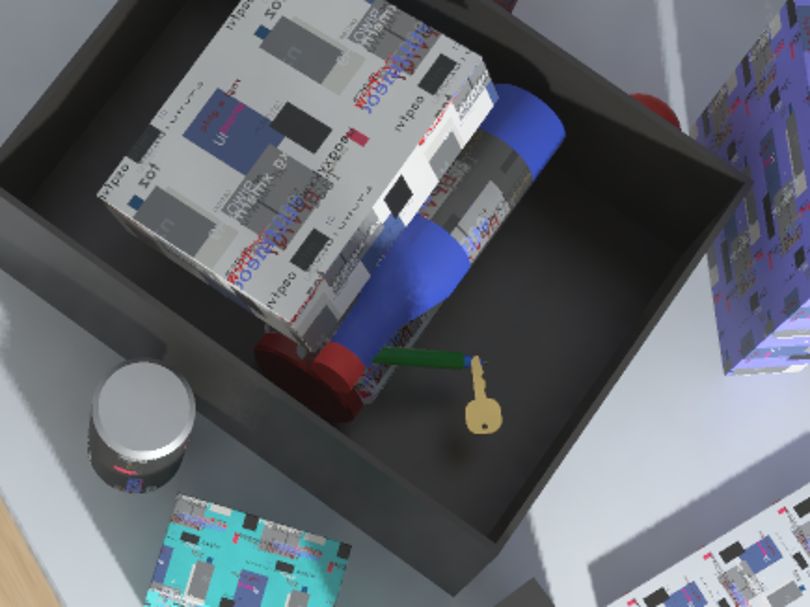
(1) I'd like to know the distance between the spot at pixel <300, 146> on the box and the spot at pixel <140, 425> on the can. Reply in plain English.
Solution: Between the spot at pixel <300, 146> on the box and the spot at pixel <140, 425> on the can, the distance is 0.2 m.
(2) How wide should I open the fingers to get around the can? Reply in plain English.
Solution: The physical width of the can comes out to 0.06 m.
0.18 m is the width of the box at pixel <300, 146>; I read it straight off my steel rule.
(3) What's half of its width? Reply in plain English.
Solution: It works out to 0.09 m.
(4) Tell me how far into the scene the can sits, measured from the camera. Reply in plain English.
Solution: The can sits 1.71 m from the camera.
